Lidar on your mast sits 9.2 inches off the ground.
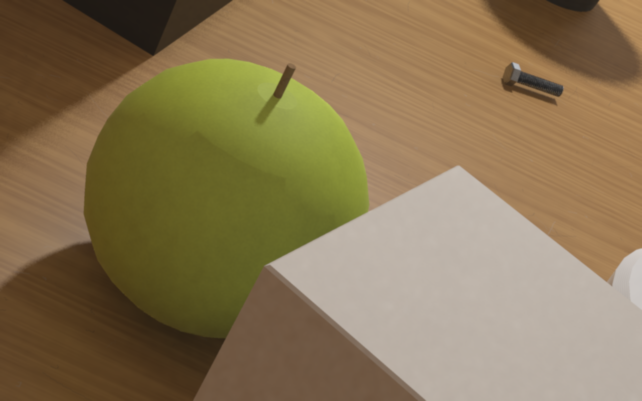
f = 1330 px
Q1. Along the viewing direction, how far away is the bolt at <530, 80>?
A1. 24.1 inches

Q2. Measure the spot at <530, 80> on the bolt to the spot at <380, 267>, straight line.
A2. 12.7 inches

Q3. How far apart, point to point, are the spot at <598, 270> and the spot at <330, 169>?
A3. 7.6 inches

